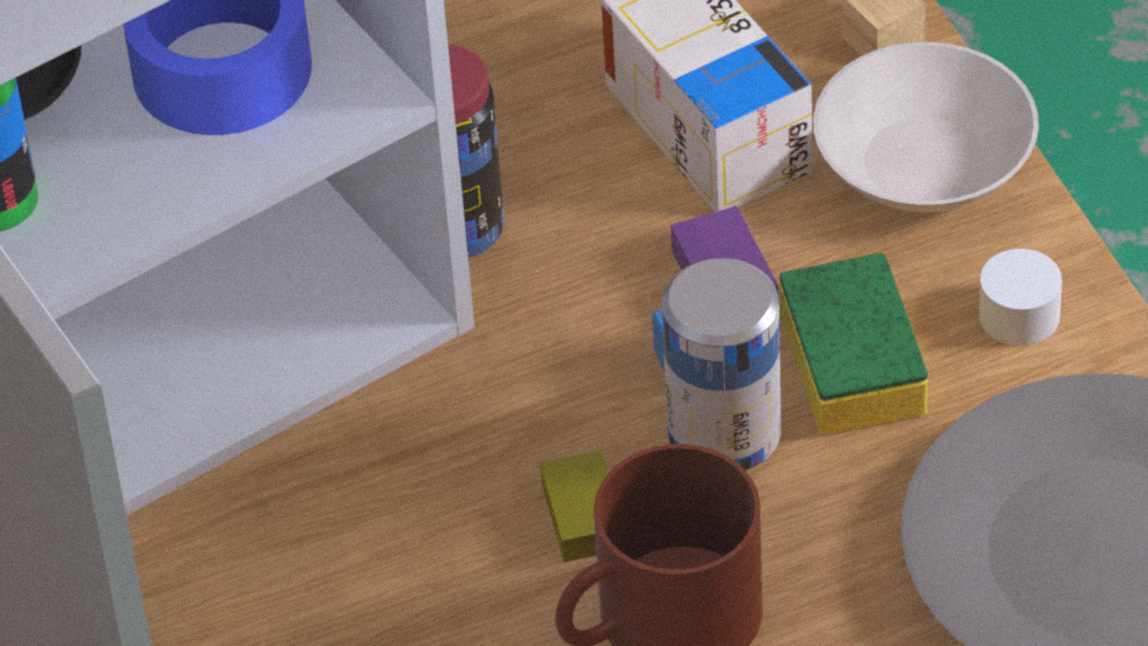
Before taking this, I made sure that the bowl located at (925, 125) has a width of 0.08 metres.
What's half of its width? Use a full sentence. Going by the figure you gave, it's 0.04 metres.
